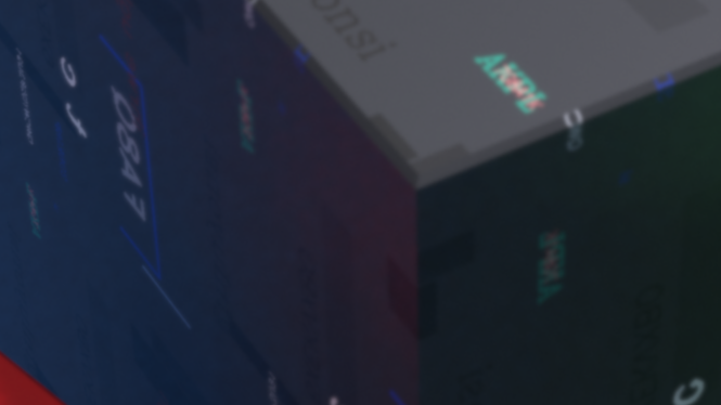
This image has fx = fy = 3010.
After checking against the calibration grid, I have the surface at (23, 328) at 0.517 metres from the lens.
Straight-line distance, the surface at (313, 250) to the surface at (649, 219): 0.042 metres.
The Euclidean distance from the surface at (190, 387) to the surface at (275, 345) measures 0.045 metres.
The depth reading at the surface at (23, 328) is 0.517 metres.
